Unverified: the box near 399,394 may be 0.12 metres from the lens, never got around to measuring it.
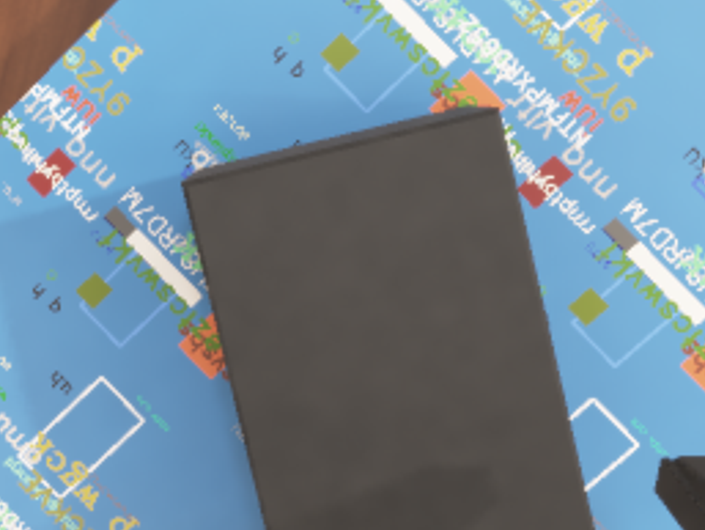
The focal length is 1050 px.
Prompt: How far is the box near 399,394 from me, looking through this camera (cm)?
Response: 15.1

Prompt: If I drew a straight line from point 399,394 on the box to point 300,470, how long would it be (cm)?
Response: 1.8

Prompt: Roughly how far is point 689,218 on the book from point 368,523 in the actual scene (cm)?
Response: 7.1

